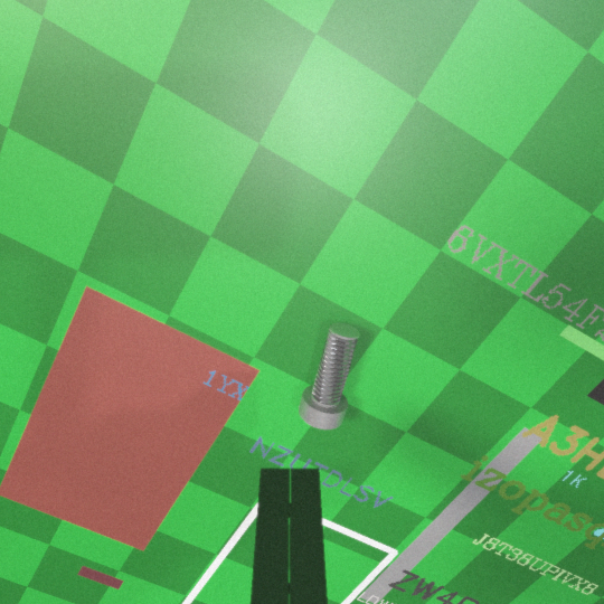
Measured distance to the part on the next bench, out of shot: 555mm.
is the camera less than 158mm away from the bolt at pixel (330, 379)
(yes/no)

Yes

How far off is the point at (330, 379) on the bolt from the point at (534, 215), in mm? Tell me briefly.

Close to 62mm.

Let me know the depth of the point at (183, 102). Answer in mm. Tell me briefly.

I'd say 111mm.

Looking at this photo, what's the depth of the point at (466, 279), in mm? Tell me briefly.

Its depth is about 128mm.

